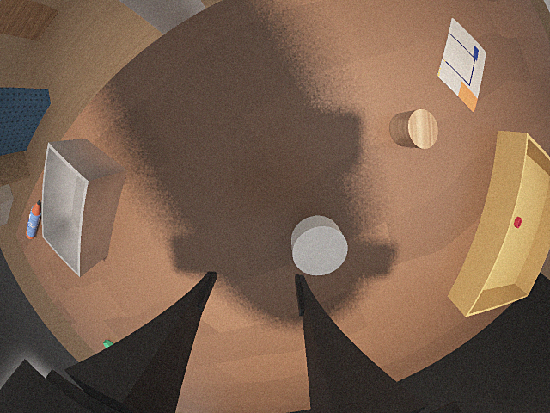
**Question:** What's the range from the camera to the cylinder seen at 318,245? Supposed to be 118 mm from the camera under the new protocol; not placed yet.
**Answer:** approximately 141 mm

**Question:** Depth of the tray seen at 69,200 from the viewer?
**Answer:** approximately 151 mm

